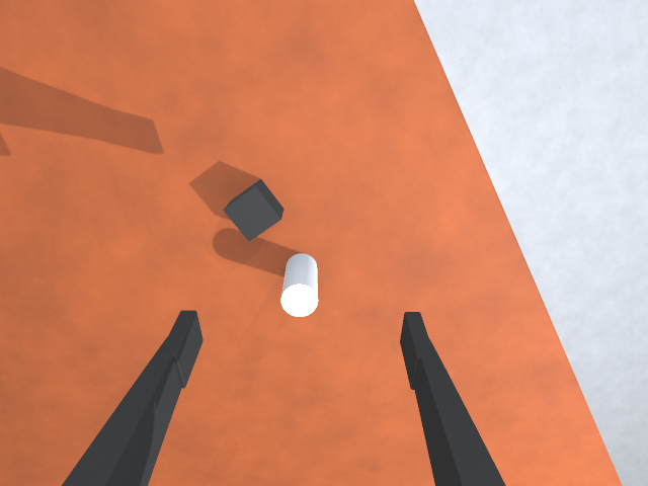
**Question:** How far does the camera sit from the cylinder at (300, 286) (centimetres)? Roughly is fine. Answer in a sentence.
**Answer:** The depth is 27 cm.

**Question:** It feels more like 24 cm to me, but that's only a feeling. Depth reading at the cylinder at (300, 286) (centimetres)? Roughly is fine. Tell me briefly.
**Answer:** Looks like 27 cm.

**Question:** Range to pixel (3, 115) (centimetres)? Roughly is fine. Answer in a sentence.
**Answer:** It's 27 cm away.

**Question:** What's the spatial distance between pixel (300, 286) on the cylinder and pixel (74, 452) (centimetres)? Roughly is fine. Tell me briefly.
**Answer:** Around 33 cm, point to point.

